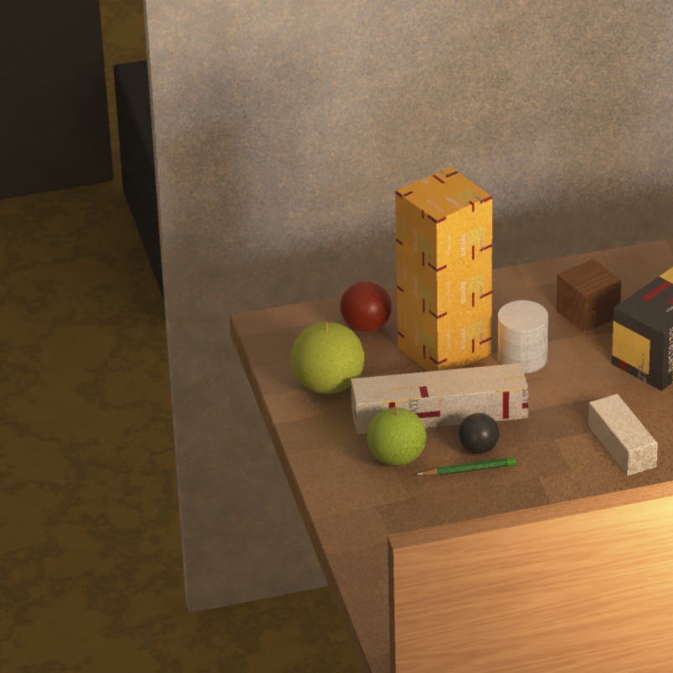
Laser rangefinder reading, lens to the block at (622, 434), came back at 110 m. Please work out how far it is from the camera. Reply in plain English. 110 m can't be right. It looks like about 3.37 m.
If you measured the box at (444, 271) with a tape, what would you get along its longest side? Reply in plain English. Looks like 0.22 m.
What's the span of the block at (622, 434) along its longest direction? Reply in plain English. Looks like 0.1 m.
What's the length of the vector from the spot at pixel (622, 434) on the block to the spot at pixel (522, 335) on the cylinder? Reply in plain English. roughly 0.18 m
